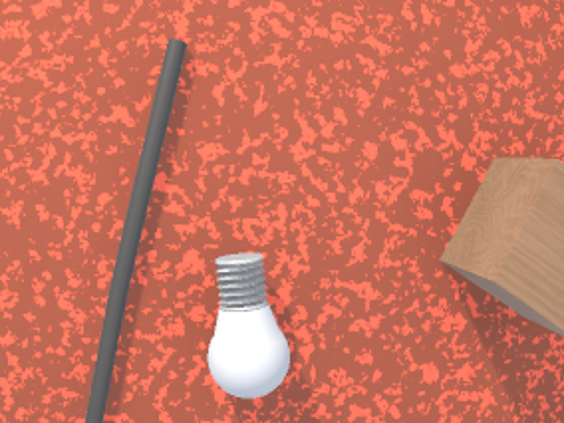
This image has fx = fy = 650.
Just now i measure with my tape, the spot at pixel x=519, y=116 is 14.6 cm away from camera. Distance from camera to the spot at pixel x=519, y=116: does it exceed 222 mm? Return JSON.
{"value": false}

